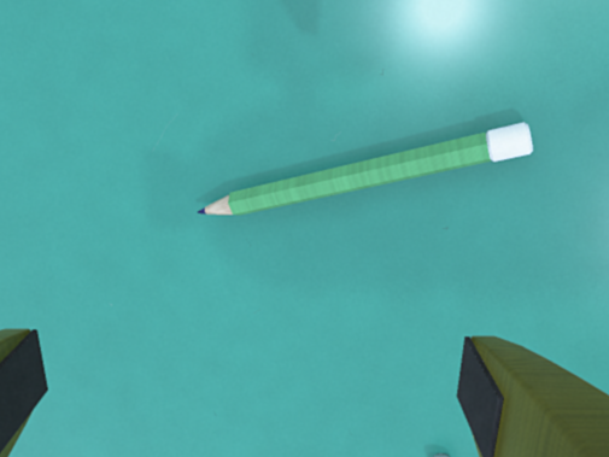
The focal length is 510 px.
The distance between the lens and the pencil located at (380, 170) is 7.4 inches.
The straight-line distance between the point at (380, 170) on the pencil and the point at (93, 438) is 11 inches.
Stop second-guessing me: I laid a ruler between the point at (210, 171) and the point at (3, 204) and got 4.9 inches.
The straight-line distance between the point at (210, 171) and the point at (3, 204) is 4.9 inches.
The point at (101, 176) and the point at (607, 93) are 8.2 inches apart.
